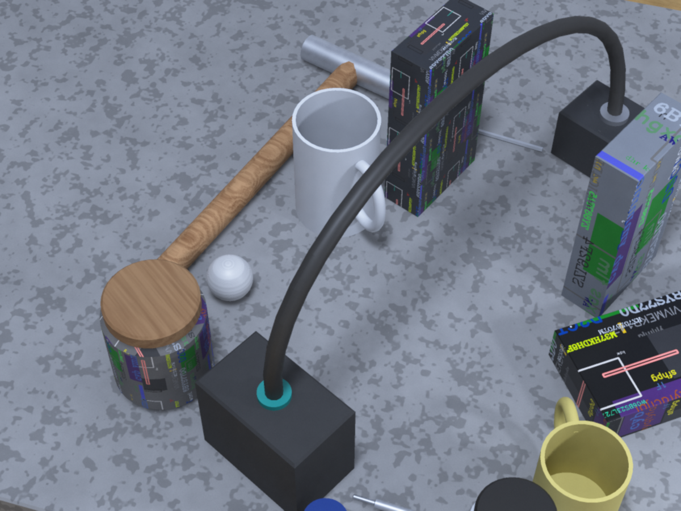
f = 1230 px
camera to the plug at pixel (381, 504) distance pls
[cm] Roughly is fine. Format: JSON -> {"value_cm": 94}
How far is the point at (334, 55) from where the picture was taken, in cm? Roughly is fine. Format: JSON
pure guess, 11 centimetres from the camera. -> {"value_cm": 121}
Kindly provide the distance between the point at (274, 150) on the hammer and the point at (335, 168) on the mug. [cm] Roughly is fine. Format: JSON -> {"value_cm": 12}
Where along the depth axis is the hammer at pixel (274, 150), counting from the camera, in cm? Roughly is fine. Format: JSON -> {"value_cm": 113}
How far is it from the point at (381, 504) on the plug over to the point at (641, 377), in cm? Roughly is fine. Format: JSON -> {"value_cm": 23}
